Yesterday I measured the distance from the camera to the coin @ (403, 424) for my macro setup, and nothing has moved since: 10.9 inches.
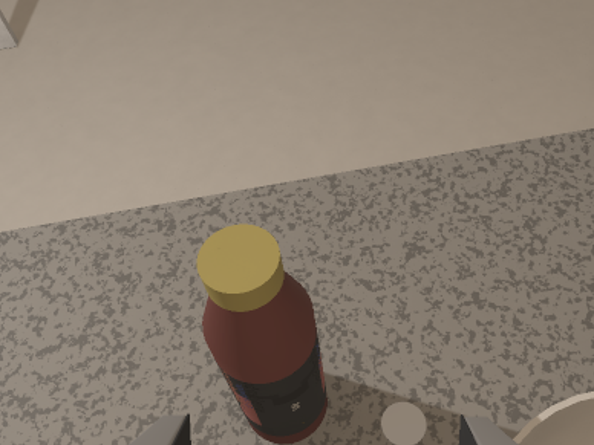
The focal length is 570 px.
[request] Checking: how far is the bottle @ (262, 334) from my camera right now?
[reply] Approximately 7.7 inches.
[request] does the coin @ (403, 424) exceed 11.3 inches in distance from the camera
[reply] Nope.
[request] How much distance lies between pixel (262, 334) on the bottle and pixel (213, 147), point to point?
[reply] Approximately 55.3 inches.
